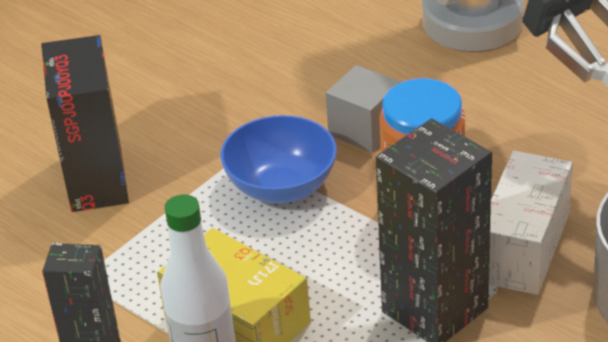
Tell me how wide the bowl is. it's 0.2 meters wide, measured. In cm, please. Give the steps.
True size = 20.0 cm (as stated)
No estimate is needed, so the answer is 20.0 cm.
